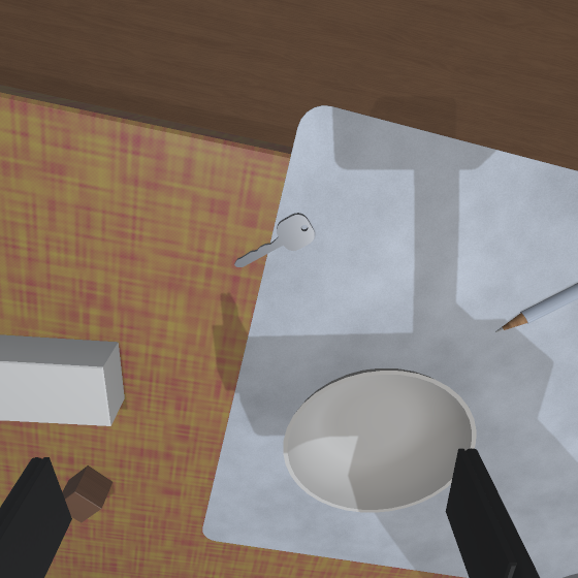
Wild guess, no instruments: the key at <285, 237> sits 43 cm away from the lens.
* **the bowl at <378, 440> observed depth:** 33 cm
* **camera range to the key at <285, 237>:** 26 cm
